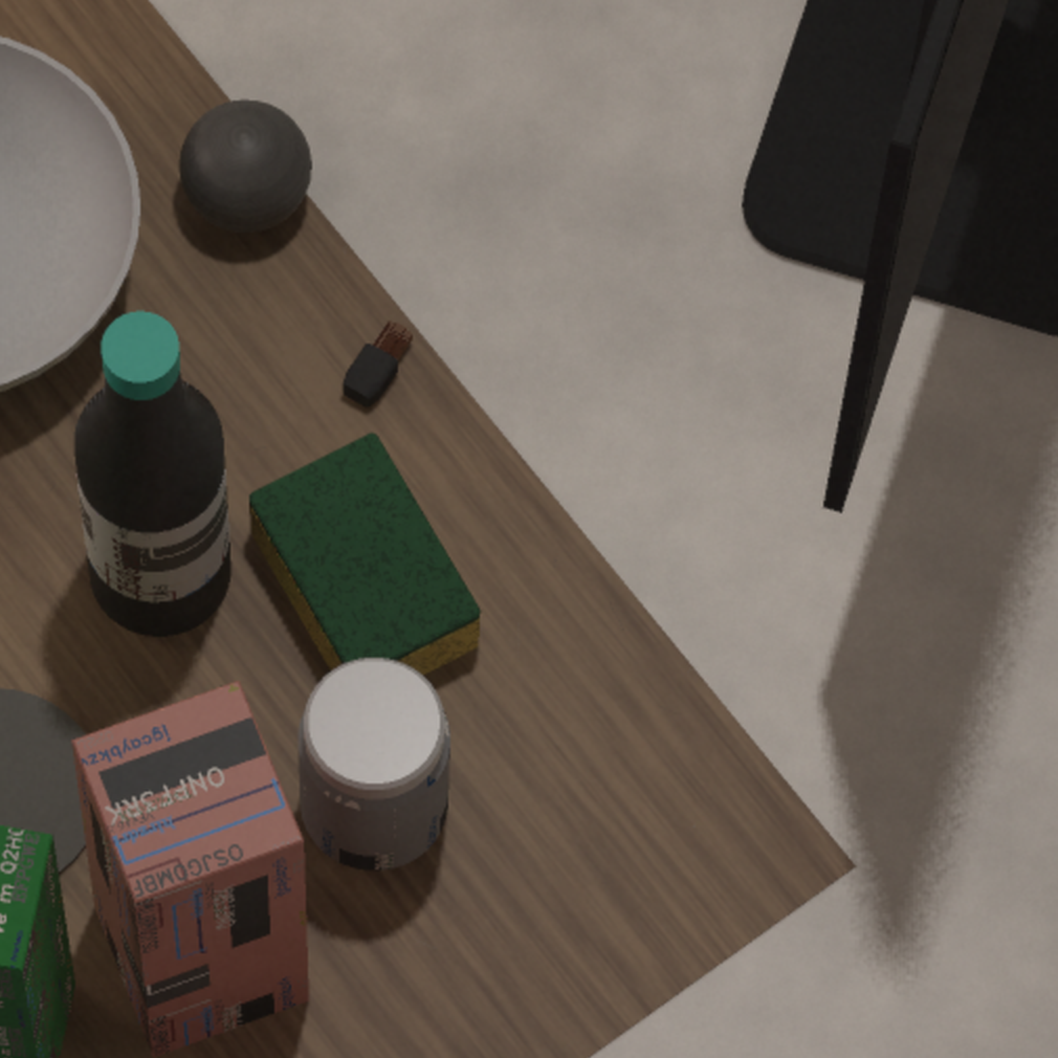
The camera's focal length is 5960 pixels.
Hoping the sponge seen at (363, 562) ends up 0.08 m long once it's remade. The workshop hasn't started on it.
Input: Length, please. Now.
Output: 0.1 m
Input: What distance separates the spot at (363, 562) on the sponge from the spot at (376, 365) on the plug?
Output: 0.1 m
